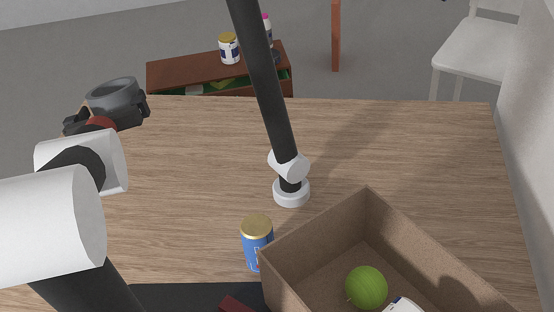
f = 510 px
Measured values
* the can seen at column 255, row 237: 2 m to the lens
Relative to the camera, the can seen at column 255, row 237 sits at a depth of 2 m.
